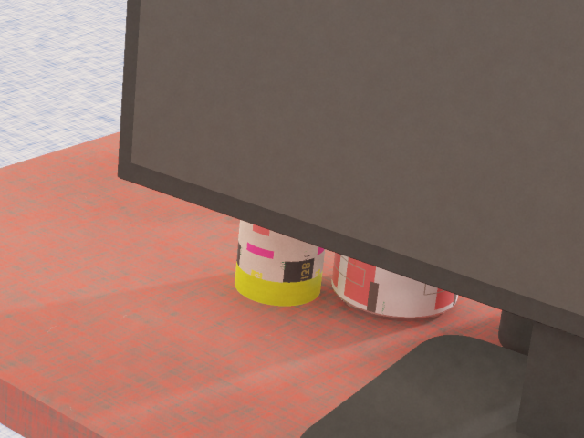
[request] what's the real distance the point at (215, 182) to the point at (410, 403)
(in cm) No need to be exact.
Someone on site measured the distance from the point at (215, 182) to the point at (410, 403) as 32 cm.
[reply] It comes to 32 cm.
